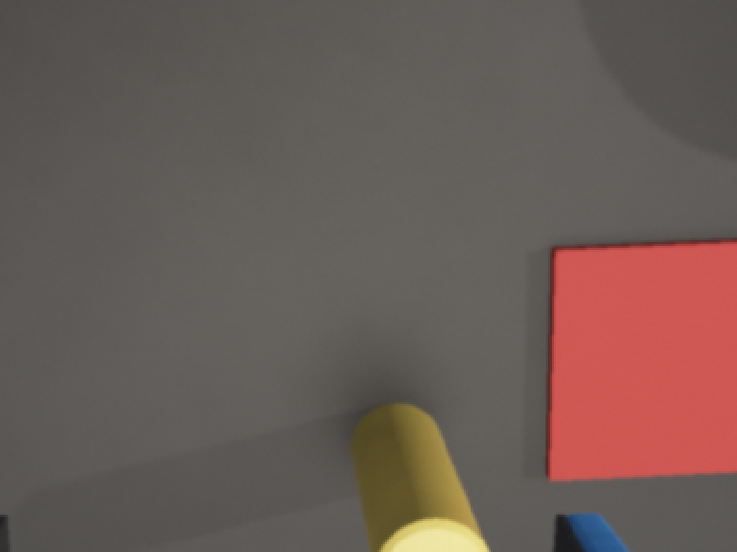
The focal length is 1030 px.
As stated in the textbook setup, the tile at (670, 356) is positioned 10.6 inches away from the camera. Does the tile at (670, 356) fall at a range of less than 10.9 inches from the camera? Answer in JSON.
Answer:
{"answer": true}
